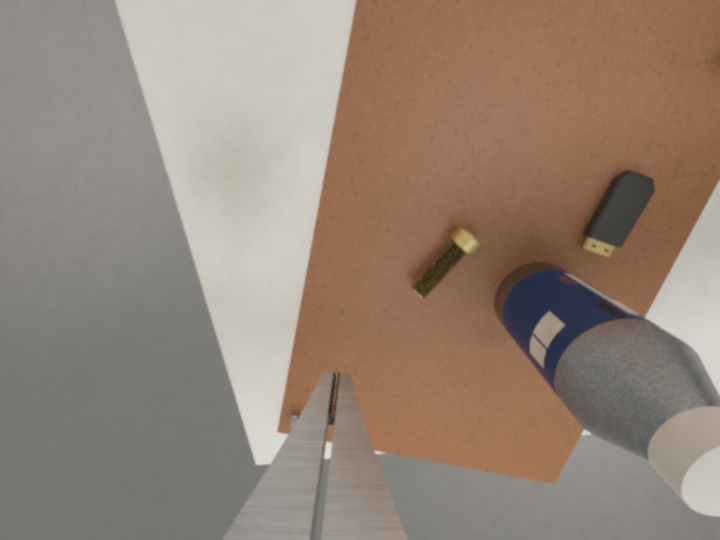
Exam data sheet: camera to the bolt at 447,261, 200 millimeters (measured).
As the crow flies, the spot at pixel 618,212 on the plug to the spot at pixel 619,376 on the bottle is 111 millimeters.
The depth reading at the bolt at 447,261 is 200 millimeters.
